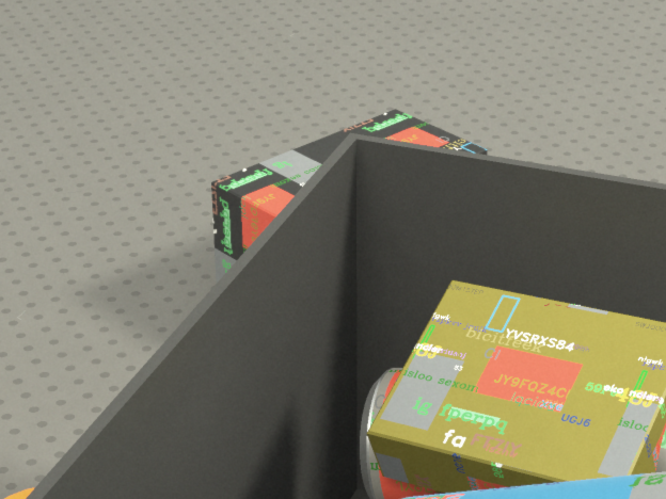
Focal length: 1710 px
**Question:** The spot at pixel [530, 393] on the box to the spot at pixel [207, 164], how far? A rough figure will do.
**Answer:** 0.48 m

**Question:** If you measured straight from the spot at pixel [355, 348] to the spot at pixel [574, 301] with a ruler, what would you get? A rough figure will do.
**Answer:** 0.1 m

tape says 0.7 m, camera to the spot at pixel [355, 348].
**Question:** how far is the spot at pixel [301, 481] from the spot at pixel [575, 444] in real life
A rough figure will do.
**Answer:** 0.15 m

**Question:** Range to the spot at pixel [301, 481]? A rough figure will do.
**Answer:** 0.66 m

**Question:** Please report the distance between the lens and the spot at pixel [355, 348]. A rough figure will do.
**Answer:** 0.7 m

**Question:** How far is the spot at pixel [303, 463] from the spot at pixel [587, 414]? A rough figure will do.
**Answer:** 0.15 m

